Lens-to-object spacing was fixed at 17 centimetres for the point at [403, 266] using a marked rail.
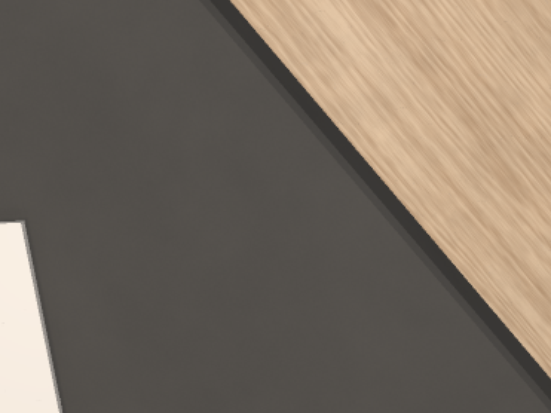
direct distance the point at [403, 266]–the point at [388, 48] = 69.9 centimetres
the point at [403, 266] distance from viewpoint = 17 centimetres
